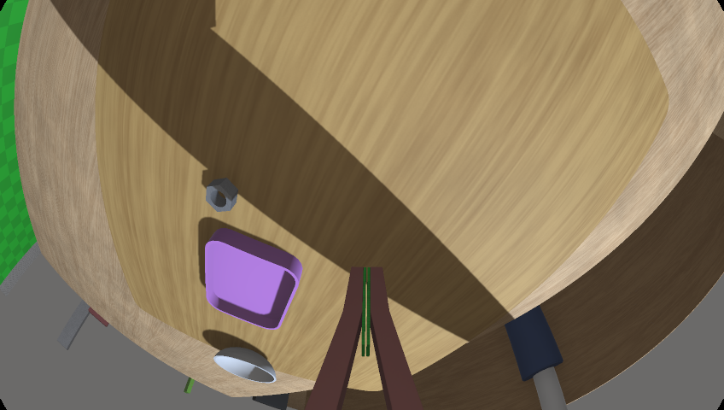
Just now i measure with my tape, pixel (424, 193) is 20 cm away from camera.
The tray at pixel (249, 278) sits 26 cm from the camera.
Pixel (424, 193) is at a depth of 20 cm.
